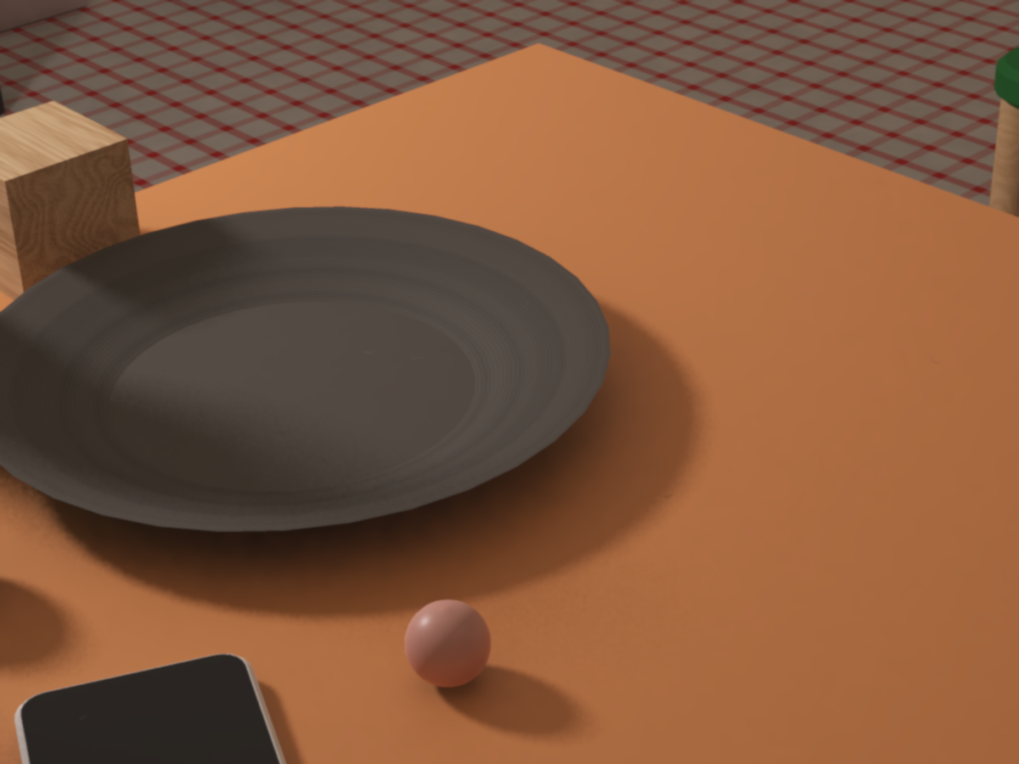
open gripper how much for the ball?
Approximately 2.6 centimeters.
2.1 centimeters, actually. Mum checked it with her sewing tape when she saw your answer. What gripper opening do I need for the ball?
That's given as 2.1 centimeters.
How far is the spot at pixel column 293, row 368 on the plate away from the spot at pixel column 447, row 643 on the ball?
I get 16.7 centimeters.
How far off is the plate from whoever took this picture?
The depth is 62.7 centimeters.
